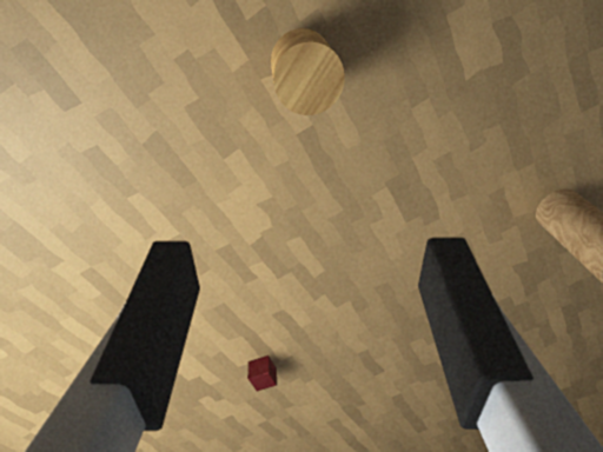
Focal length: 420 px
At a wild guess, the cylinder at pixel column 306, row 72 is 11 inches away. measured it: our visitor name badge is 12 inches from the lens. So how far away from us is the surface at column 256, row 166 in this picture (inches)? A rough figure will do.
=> 11 inches
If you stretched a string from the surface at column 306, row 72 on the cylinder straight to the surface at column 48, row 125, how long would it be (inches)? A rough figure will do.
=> 6 inches
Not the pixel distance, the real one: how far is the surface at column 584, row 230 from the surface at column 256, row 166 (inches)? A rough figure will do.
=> 9 inches
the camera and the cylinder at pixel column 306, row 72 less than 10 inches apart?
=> yes
